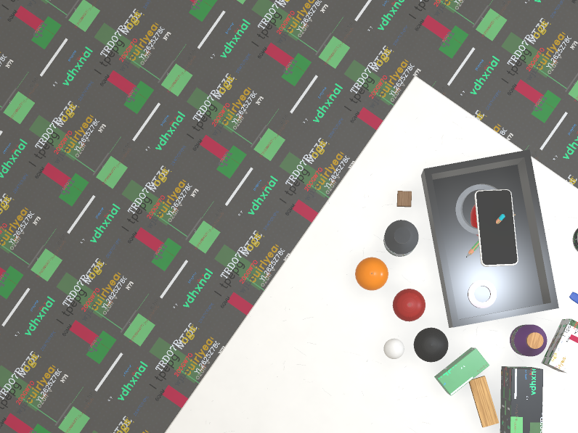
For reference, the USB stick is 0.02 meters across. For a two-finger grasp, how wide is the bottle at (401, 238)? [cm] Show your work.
Depth ≈ 394.5 cm
Opposite edges: (385, 230), (415, 245)
Span in the image = √((415 - 385)² + (245 - 230)²) = 34 px
Focal length ≈ 2120 px
Actual span = depth × span in the image / focal length = 394.5 × 34 / 2120 = 6.3 cm
